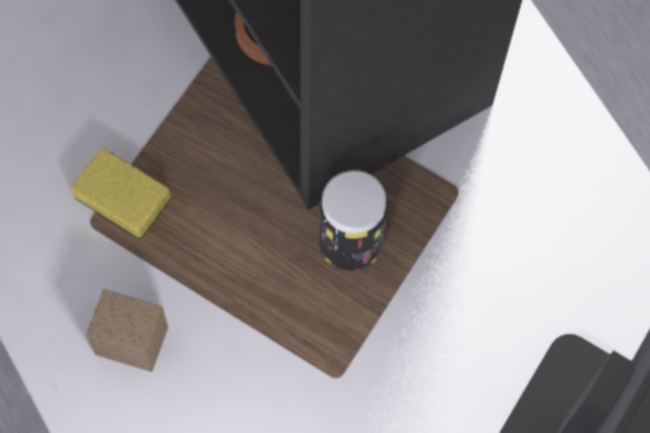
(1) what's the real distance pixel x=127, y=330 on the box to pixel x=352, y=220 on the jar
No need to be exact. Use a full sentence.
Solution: Taking depth into account, pixel x=127, y=330 on the box and pixel x=352, y=220 on the jar are 0.3 m apart.
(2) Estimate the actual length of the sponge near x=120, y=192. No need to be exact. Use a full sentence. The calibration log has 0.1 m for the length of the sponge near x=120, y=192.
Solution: The overall length of the sponge near x=120, y=192 works out to 0.1 m.
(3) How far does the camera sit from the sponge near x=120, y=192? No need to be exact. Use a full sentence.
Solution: Along the camera's viewing axis, the sponge near x=120, y=192 is 1.8 m out.
